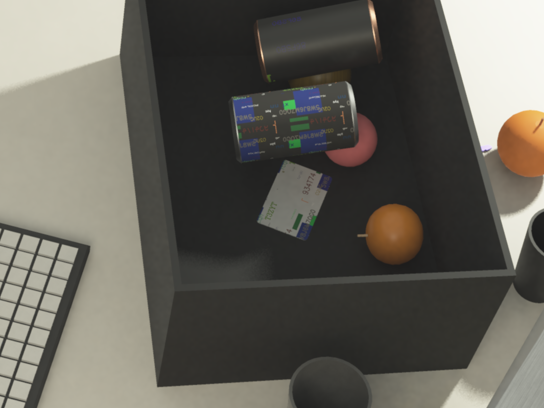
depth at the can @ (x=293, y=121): 1.44 m
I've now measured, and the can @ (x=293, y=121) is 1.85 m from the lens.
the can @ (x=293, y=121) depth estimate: 1.85 m
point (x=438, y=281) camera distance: 1.65 m
